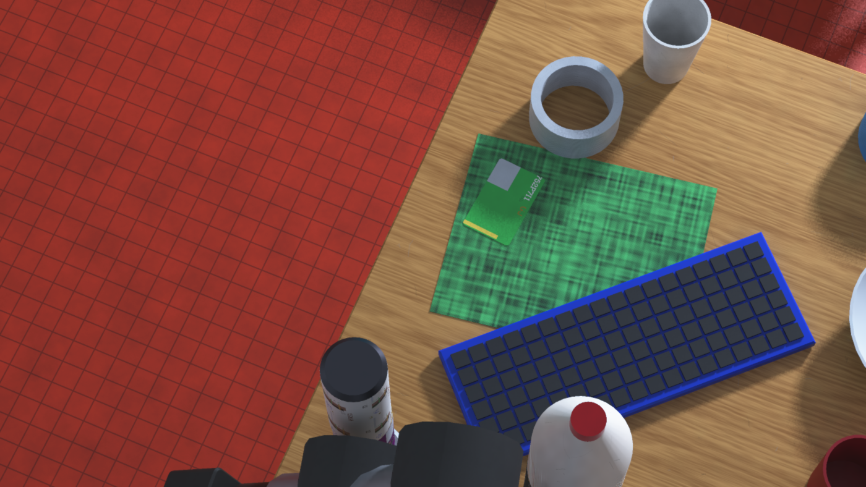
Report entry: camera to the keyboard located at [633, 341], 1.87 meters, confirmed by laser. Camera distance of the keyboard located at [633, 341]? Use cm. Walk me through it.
Depth = 187.0 cm, as given
There's nothing to calculate: the depth is 187.0 cm.
